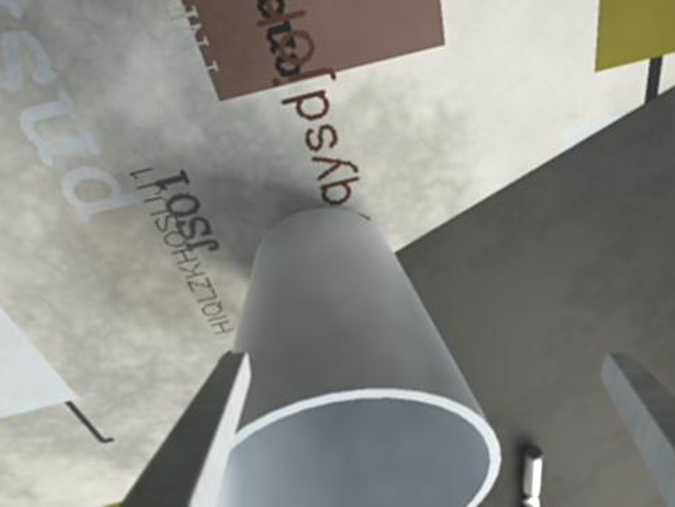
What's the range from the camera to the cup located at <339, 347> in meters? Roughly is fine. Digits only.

0.14

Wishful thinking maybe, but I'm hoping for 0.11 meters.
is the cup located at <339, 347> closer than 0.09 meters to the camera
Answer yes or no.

No.

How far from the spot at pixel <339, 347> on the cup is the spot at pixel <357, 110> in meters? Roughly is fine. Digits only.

0.1

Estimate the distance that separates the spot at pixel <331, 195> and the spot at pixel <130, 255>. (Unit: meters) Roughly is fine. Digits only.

0.09

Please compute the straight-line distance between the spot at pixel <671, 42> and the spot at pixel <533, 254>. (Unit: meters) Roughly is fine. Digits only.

0.1

